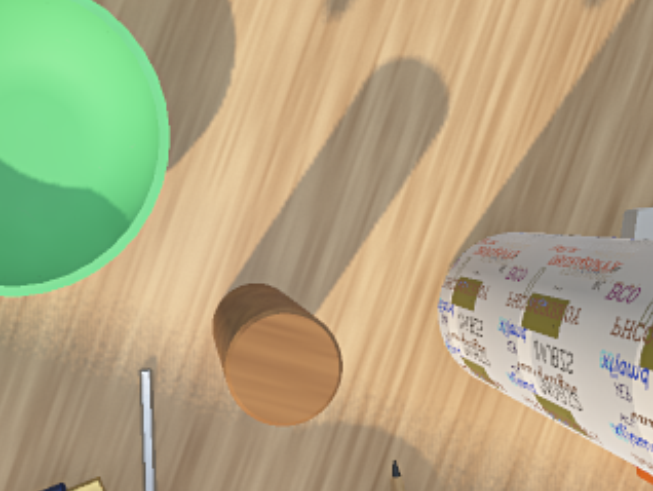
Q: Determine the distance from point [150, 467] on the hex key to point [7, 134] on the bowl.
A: 11.9 cm.
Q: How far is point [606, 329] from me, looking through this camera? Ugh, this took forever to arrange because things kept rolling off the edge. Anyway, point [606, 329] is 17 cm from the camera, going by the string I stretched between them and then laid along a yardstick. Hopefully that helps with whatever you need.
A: 17 cm.
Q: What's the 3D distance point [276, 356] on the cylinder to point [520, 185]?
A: 12.6 cm.
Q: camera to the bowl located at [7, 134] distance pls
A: 23.8 cm.
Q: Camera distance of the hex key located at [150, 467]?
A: 25.1 cm.
